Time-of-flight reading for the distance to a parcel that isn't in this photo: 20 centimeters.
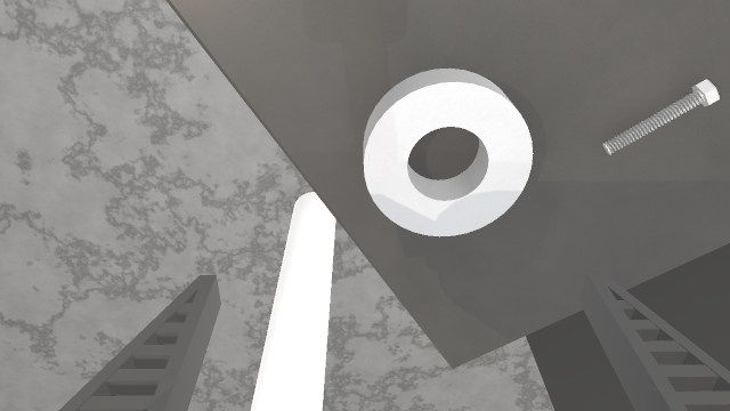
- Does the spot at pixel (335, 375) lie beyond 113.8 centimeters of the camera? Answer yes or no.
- yes
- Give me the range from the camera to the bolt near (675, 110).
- approx. 21.5 centimeters
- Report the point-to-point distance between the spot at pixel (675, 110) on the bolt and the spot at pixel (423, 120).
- approx. 10.3 centimeters
